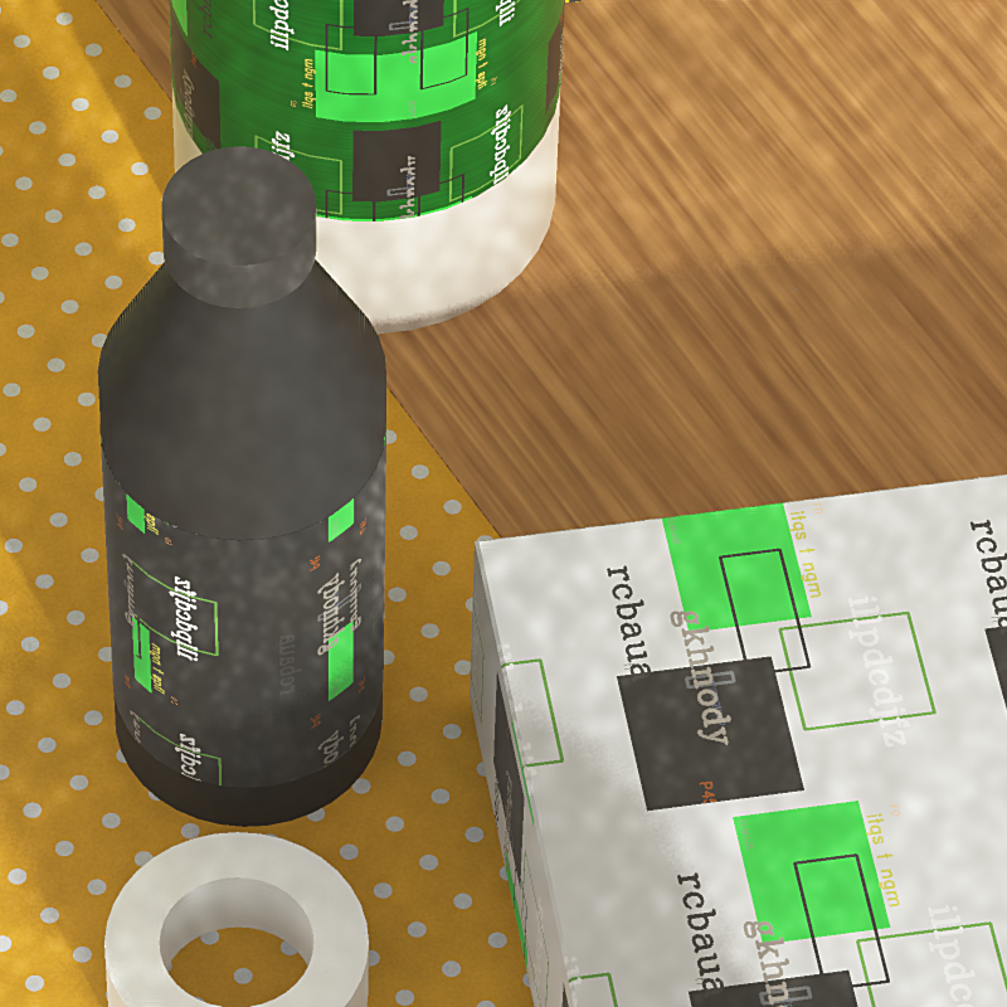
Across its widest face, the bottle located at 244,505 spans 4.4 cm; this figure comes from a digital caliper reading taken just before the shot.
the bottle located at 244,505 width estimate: 4.4 cm
